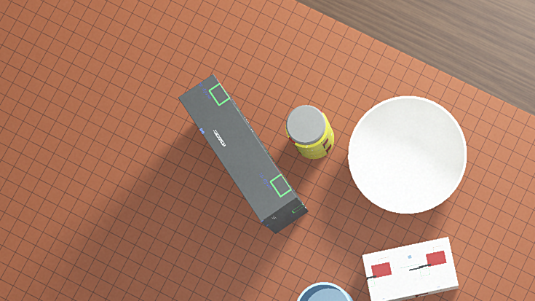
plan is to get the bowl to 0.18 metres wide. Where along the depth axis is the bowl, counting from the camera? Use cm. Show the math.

Real size ≈ 17.3 cm
Edges: (349, 154), (466, 154)
Apparent size = 466 - 349 = 117 px
Focal length ≈ 1380 px
Distance = focal length × real size / apparent size = 1380 × 17.3 / 117 = 204.1 cm
